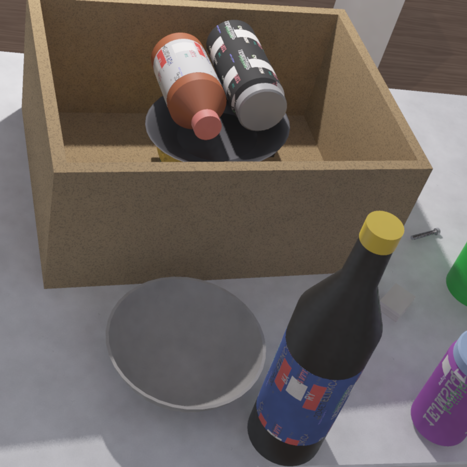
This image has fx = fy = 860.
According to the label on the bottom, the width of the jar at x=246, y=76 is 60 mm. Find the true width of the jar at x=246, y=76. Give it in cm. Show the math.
Real size ≈ 6.0 cm (your figure)
There's nothing to calculate: the width is 6.0 cm.
